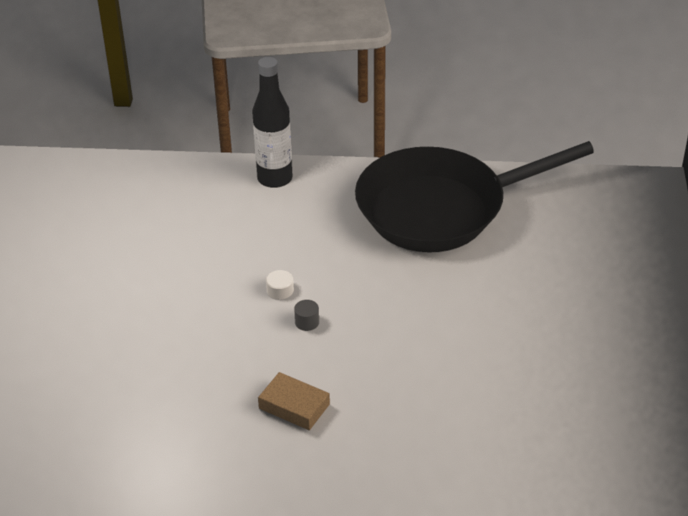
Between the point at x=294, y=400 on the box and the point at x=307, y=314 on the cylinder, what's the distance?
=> 0.17 m
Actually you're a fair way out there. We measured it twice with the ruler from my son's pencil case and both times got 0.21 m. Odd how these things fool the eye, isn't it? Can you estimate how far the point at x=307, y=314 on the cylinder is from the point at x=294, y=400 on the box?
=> 0.21 m
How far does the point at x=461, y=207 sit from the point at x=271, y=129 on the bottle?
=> 0.42 m
